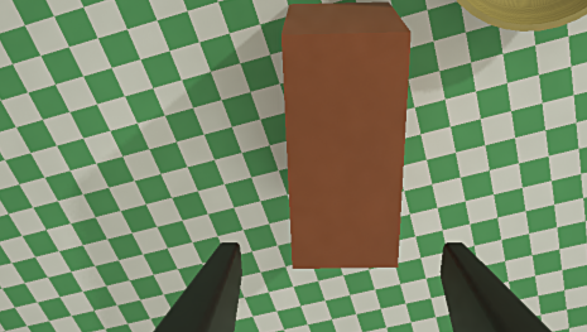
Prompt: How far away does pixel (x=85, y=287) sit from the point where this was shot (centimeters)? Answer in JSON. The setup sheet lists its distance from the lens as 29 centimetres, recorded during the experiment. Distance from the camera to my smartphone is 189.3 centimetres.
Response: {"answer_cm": 29}

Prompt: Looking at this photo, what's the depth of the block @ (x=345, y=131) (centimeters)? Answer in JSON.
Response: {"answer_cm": 18}

